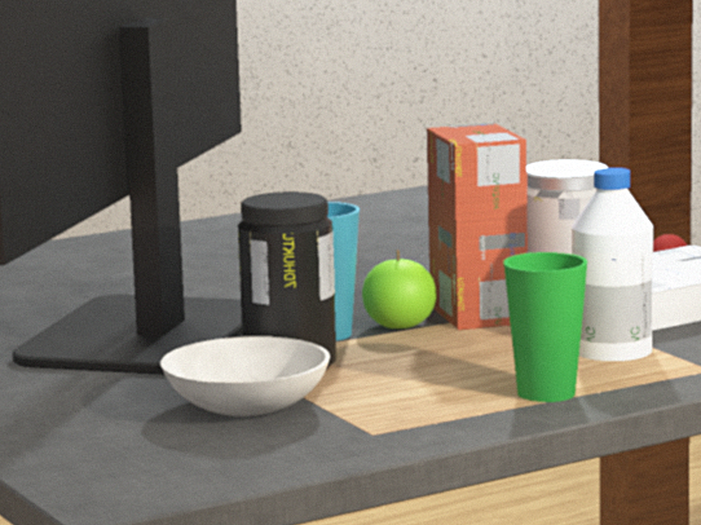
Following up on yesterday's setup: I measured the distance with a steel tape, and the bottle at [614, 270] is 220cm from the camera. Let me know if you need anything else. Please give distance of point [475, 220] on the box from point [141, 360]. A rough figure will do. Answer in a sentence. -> Measured point to point, point [475, 220] on the box and point [141, 360] are 37cm apart.
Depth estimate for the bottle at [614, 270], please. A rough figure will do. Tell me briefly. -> The camera is separated from the bottle at [614, 270] by 220cm.
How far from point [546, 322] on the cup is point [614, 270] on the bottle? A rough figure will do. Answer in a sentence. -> Taking depth into account, point [614, 270] on the bottle and point [546, 322] on the cup are 16cm apart.
